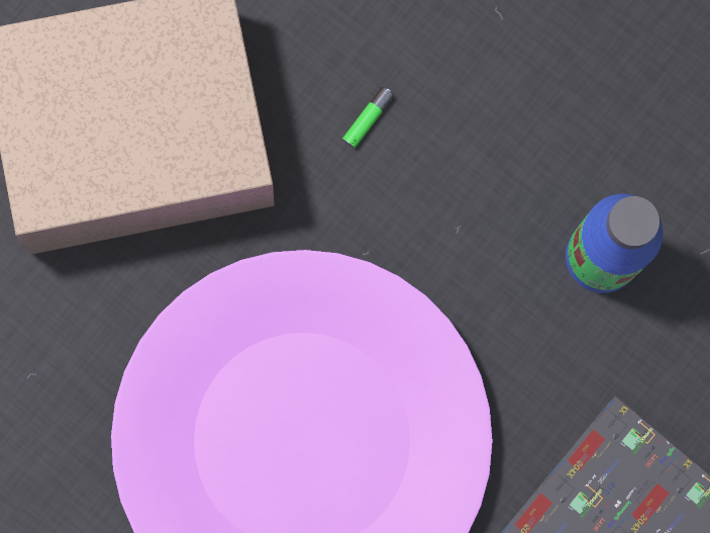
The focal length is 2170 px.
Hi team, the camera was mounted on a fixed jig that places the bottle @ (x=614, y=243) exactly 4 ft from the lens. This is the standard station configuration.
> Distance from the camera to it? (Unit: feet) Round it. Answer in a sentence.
The depth is 4 ft.
